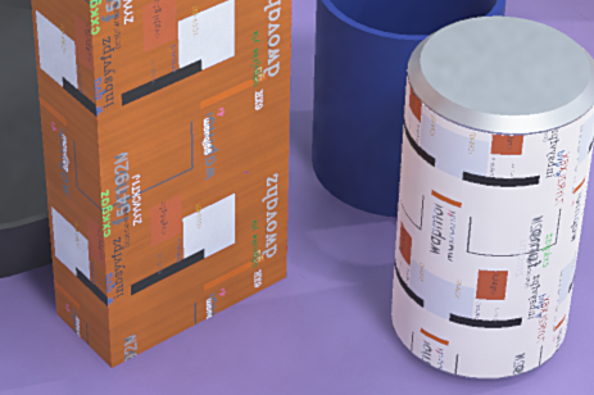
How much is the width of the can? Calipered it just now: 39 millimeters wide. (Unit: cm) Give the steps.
Real size: about 3.9 cm (given)
Answer: 3.9 cm
